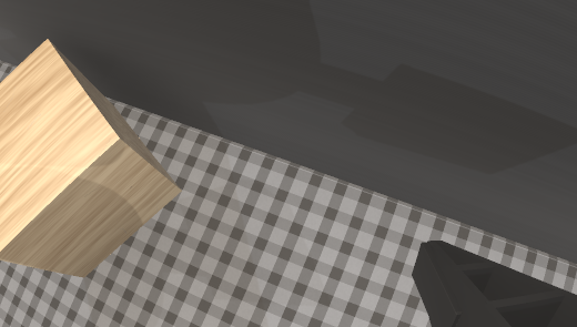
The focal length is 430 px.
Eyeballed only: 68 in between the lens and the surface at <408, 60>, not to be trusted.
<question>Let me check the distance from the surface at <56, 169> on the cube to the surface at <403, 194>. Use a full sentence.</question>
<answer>A straight line from the surface at <56, 169> on the cube to the surface at <403, 194> would be 4.4 in long.</answer>
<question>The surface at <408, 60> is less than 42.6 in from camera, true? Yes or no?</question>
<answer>yes</answer>
